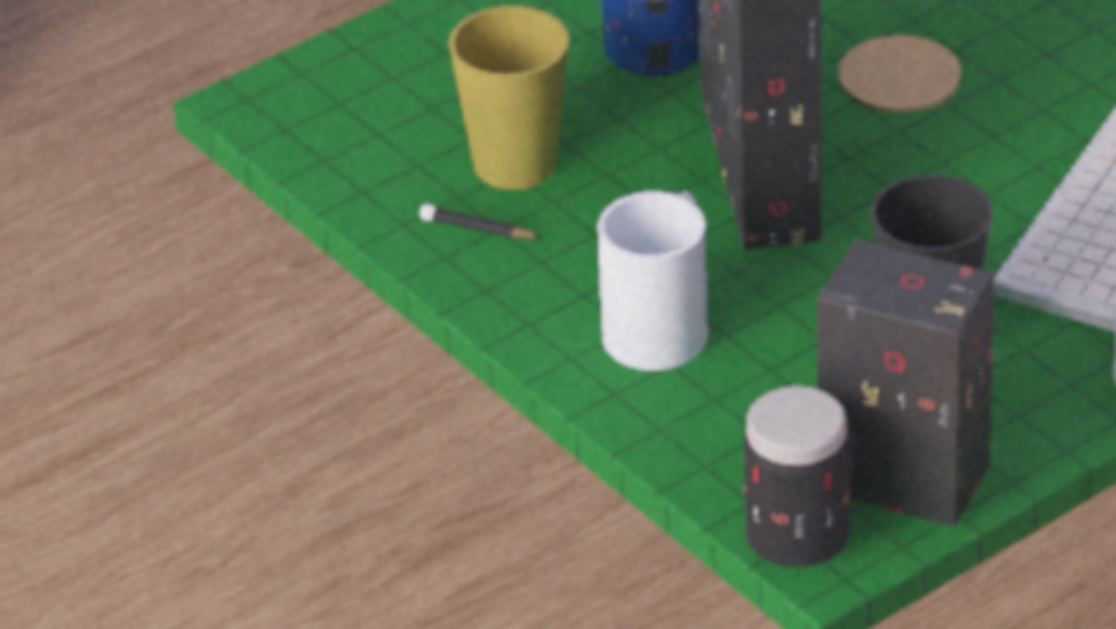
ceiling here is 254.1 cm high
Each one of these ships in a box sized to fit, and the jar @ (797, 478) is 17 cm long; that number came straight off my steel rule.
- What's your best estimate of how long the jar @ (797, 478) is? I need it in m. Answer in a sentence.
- The true length of the jar @ (797, 478), not its pixel size, is 0.17 meters.
